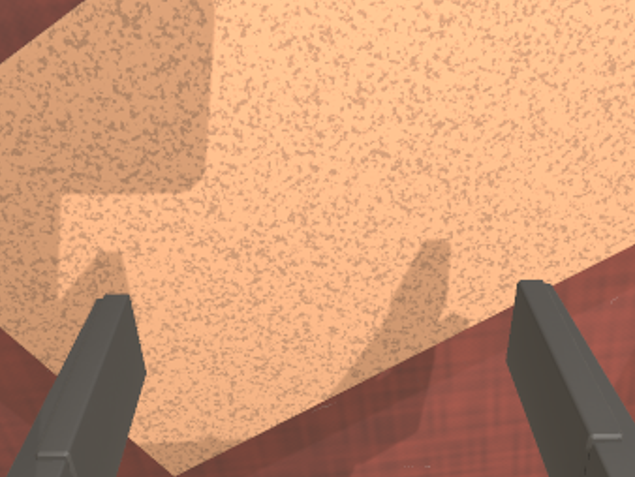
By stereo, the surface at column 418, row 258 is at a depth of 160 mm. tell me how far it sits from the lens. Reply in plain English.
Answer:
The surface at column 418, row 258 sits 160 mm from the camera.
